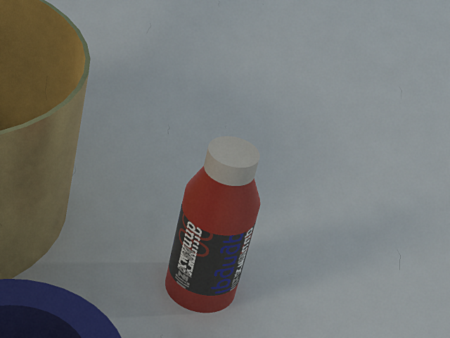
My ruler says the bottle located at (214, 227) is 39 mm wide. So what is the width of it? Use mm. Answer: 39 mm.
